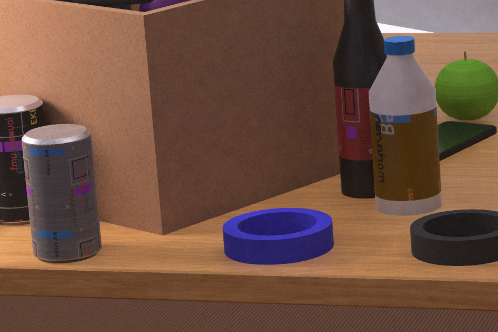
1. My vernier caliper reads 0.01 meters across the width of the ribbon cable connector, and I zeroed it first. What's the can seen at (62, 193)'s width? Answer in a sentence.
Width-wise, the can seen at (62, 193) comes in at 0.06 meters.
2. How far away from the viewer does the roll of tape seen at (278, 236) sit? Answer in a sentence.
Along the camera's viewing axis, the roll of tape seen at (278, 236) is 2.1 meters out.
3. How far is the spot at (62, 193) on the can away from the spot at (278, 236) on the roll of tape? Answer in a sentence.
From the spot at (62, 193) on the can to the spot at (278, 236) on the roll of tape it is 0.21 meters.
